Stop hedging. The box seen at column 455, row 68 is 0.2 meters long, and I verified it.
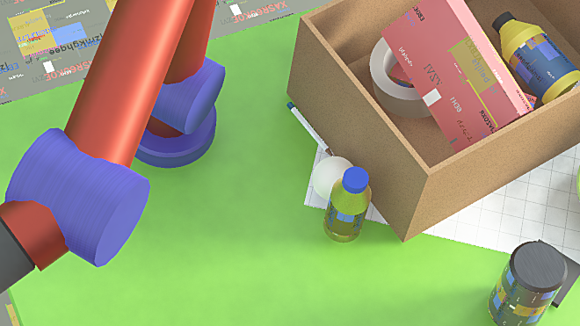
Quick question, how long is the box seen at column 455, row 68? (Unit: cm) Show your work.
True size = 20.0 cm (your figure)
No estimate is needed, so the answer is 20.0 cm.
